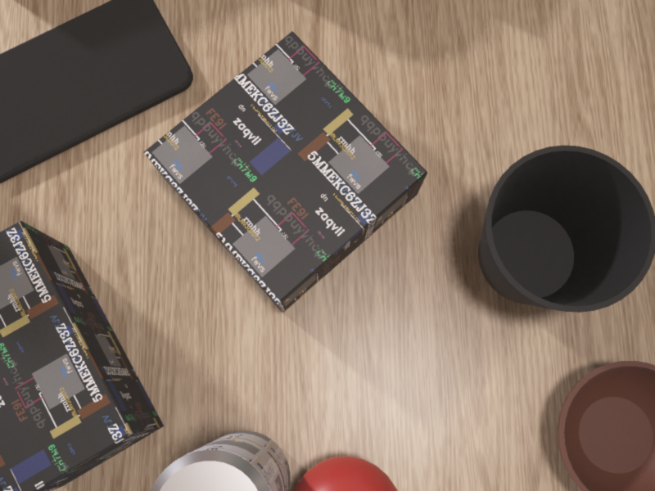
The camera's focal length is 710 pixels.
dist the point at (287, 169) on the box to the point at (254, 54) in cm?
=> 11 centimeters.
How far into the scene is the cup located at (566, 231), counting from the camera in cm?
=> 43.7 centimeters.
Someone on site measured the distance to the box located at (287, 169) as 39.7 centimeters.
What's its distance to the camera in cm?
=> 39.7 centimeters.
